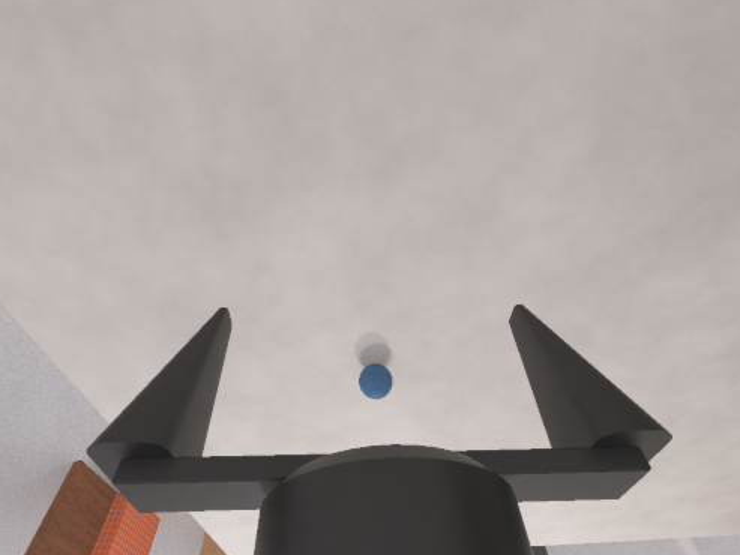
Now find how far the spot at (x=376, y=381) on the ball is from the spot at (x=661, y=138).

23.7 centimetres

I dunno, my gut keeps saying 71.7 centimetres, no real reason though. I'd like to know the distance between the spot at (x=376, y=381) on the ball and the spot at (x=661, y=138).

23.7 centimetres

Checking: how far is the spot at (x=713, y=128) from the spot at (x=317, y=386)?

31.6 centimetres

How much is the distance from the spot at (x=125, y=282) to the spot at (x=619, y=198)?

31.4 centimetres

